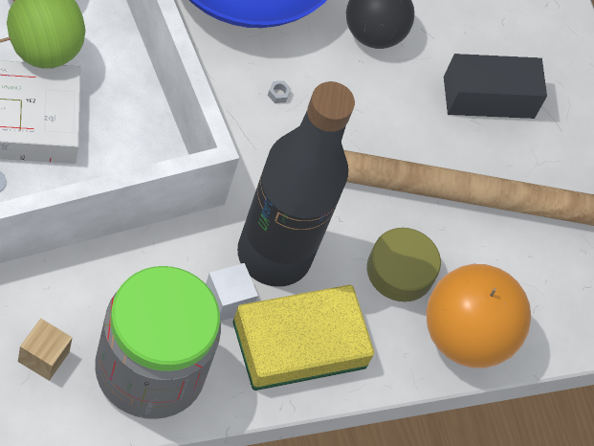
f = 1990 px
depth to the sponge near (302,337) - 1.5 m
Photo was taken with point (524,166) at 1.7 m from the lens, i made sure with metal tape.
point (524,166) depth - 1.7 m
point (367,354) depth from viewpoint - 1.6 m
